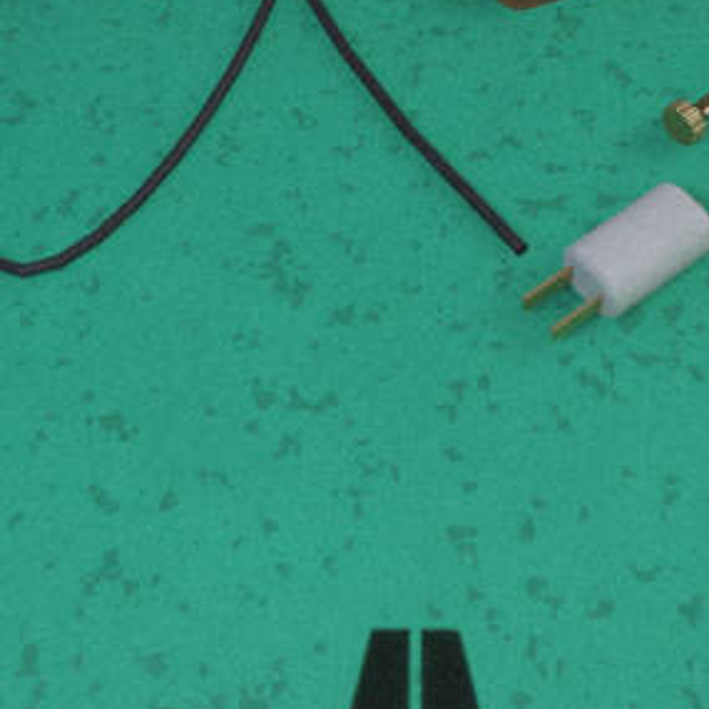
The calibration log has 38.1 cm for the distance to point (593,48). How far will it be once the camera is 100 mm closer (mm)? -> 281 mm
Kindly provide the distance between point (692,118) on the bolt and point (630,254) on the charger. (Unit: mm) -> Approximately 59 mm
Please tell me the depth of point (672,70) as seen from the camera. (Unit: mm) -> Approximately 371 mm
